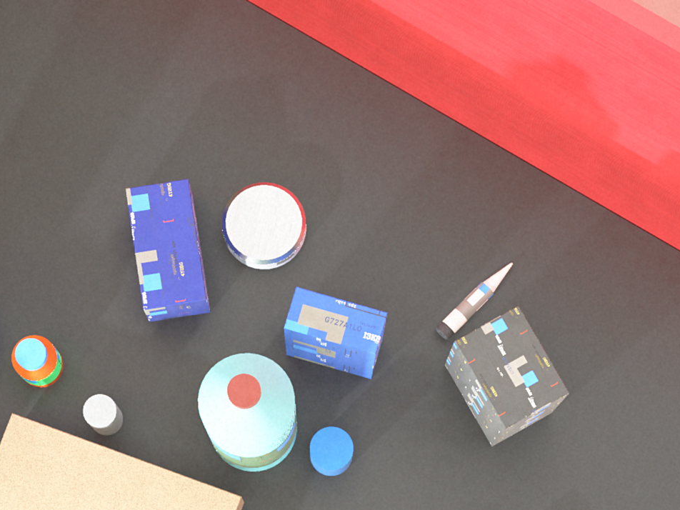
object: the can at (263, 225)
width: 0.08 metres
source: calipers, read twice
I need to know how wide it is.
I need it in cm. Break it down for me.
Actual span ≈ 8.0 cm (from the question)
There's nothing to calculate: the width is 8.0 cm.
